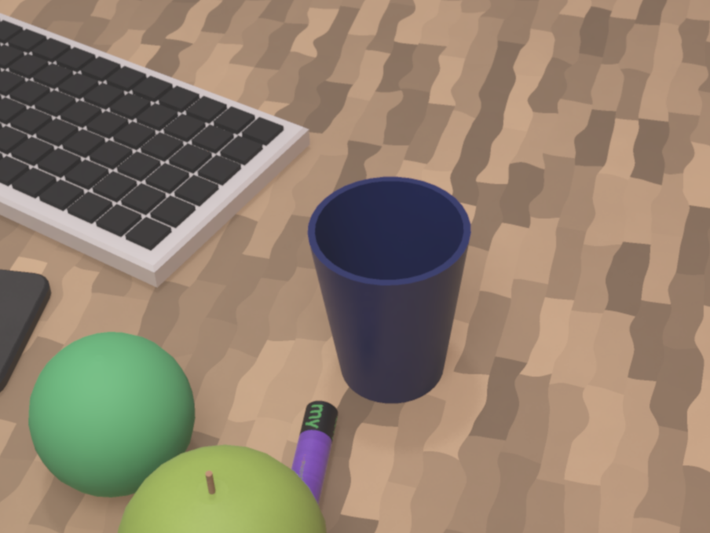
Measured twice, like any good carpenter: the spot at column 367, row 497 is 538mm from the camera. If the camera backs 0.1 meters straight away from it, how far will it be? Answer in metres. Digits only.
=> 0.638
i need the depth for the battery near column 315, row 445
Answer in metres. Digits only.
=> 0.541
